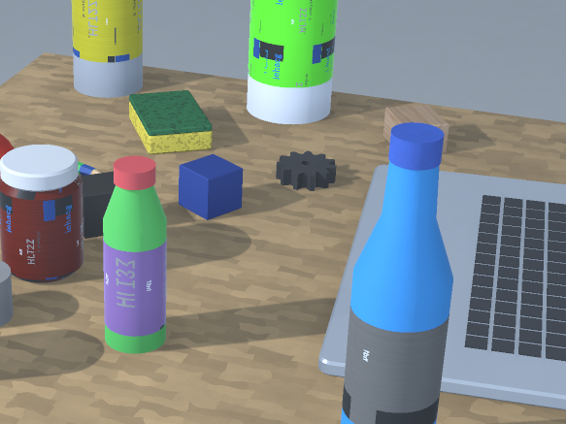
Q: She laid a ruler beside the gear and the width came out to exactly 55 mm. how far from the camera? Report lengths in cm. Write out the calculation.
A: Real size ≈ 5.5 cm (from the question)
Endpoints: (276, 171), (335, 171)
Size in the image = 335 − 276 = 59 px
Focal length ≈ 1340 px
Distance from the camera = focal length × real size / size in the image = 1340 × 5.5 / 59 = 124.9 cm
